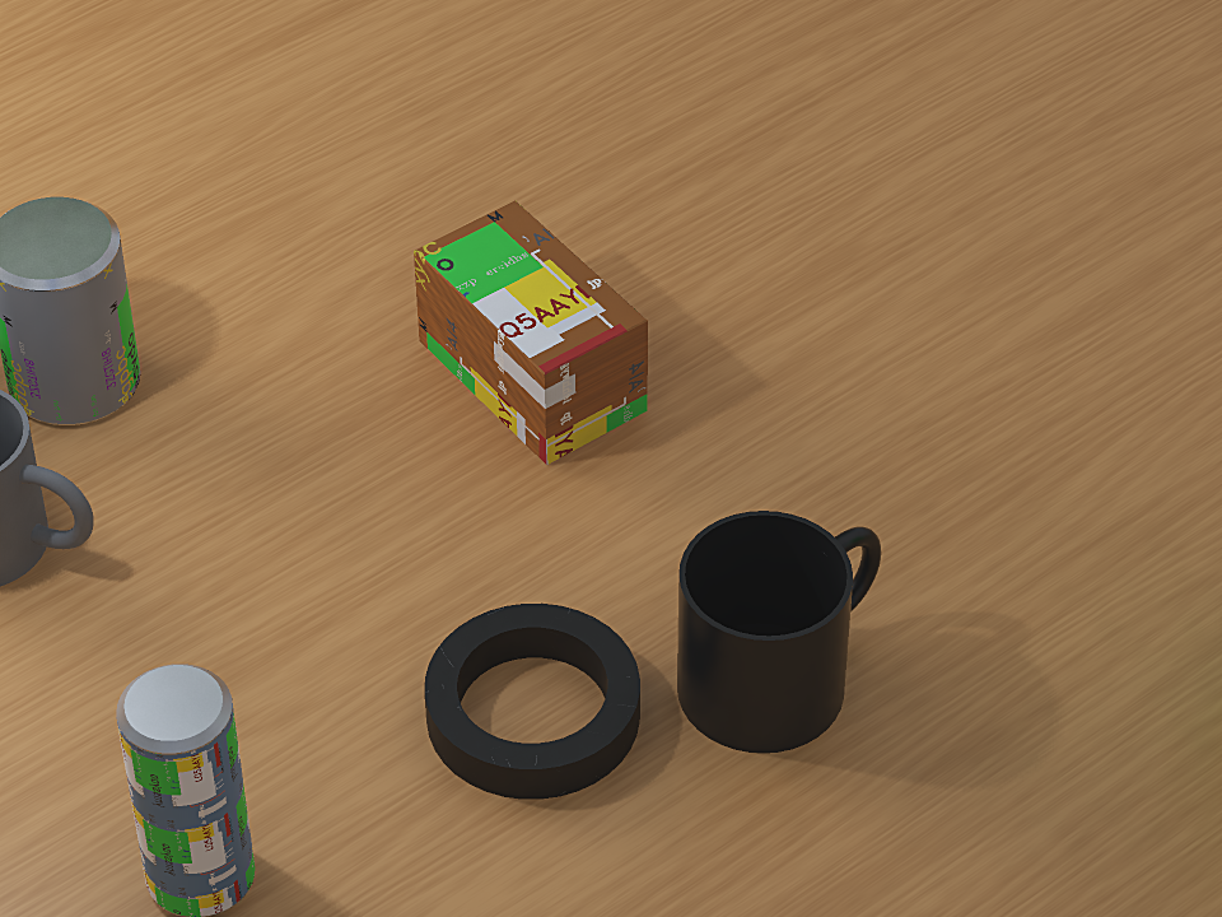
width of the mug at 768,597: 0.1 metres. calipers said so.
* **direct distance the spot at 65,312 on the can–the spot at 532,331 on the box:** 0.29 metres.
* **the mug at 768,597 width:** 0.1 metres.
